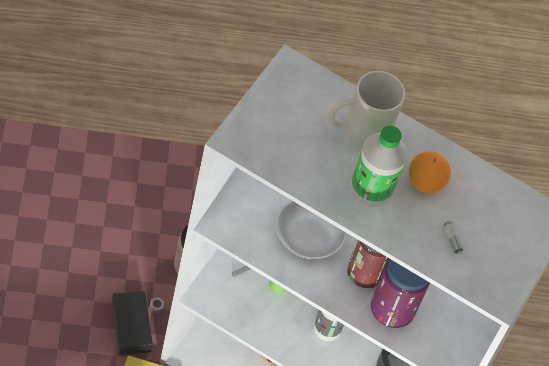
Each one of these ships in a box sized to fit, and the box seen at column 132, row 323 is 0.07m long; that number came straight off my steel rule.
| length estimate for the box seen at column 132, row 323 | 0.07m |
